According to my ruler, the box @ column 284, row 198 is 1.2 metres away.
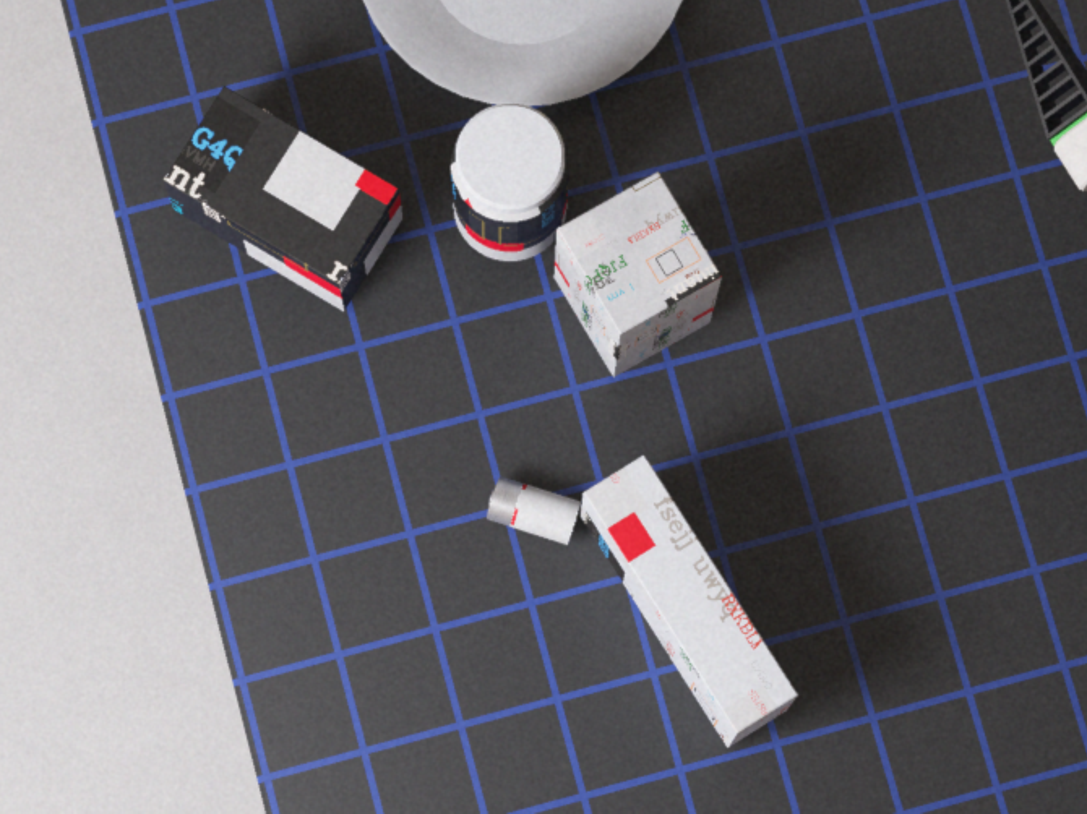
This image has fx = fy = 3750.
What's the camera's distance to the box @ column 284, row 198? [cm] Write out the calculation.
Depth ≈ 120.0 cm (as stated)
So the depth is 120.0 cm.
